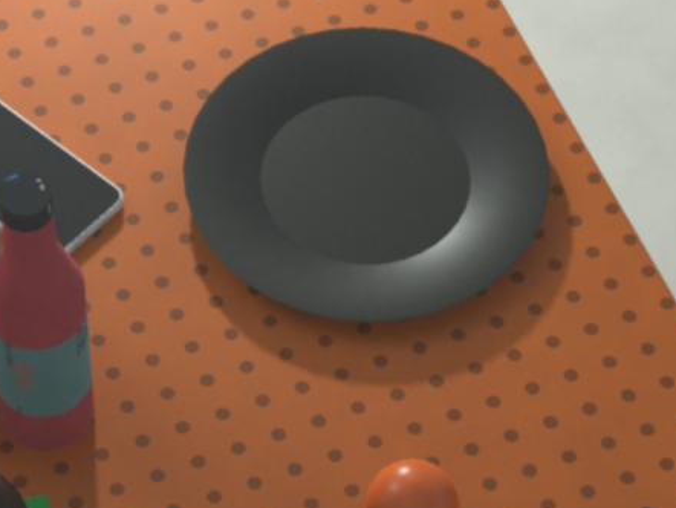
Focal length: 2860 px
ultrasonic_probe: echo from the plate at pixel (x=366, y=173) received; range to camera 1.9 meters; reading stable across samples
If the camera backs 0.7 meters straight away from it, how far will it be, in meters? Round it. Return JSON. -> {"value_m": 2.6}
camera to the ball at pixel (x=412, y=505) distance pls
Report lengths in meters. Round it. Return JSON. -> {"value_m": 1.7}
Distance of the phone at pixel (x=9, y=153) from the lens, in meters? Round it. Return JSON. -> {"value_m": 1.9}
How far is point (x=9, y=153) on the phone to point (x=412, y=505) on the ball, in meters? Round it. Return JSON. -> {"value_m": 0.4}
